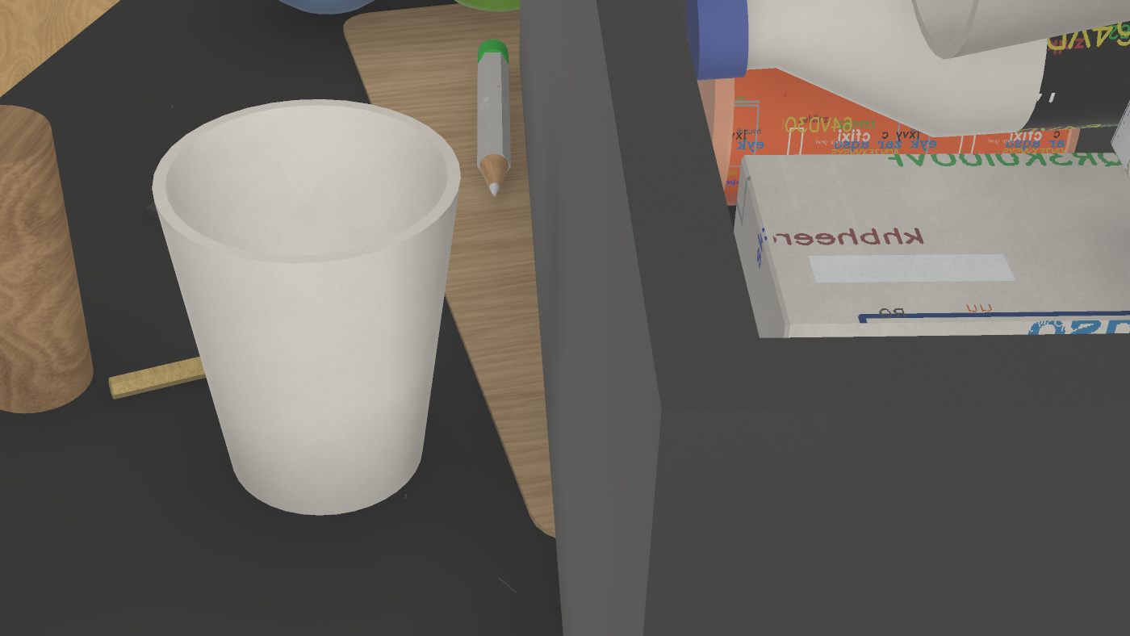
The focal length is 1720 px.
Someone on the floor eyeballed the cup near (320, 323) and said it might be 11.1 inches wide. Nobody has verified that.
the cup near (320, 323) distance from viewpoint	15.3 inches
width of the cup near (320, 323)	2.5 inches
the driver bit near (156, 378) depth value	18.5 inches
